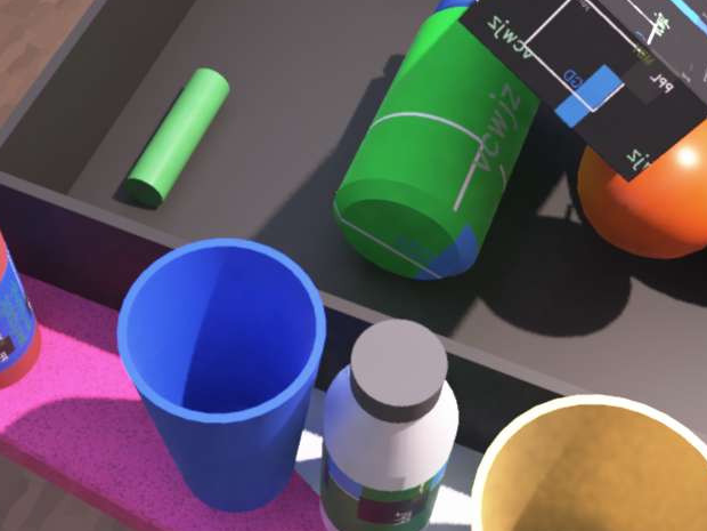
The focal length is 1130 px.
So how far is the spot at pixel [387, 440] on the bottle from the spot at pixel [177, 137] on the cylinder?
22.1 cm
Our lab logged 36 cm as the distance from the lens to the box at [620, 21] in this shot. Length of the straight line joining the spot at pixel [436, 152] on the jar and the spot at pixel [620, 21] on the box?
12.2 cm
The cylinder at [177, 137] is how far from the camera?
52.4 cm
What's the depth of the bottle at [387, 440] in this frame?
36.1 cm
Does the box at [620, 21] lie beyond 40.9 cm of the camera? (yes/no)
no
